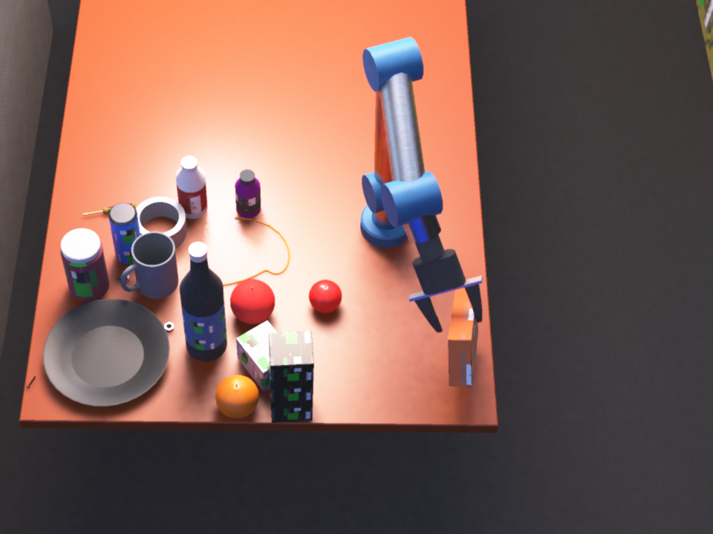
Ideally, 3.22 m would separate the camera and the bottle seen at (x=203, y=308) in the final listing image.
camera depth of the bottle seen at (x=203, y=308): 2.38 m
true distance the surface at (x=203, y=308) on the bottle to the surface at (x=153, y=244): 0.26 m
